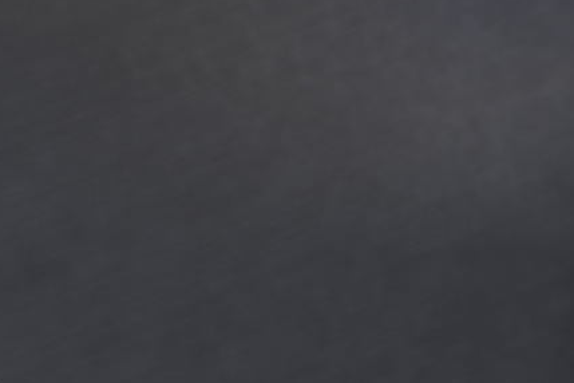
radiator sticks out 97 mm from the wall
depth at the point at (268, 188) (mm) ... 213
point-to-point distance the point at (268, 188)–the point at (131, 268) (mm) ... 20
